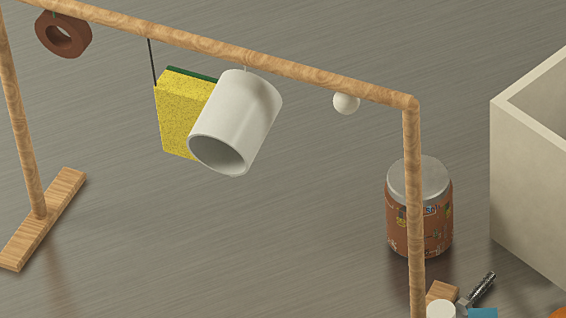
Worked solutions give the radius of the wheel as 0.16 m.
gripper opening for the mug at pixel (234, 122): 0.07 m
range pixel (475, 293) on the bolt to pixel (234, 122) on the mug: 0.4 m
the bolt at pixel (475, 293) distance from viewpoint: 2.34 m
